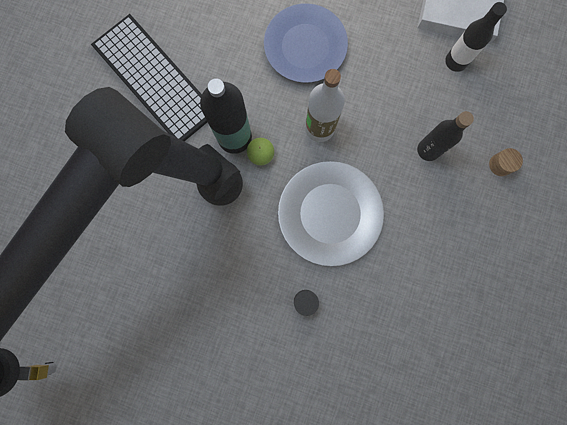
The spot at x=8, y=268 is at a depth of 0.558 meters.
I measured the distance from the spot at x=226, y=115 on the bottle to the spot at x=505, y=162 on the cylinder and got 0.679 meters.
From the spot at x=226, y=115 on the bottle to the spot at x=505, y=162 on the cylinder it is 0.679 meters.
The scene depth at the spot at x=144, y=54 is 1.135 meters.
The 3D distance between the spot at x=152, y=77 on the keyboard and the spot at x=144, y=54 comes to 0.066 meters.
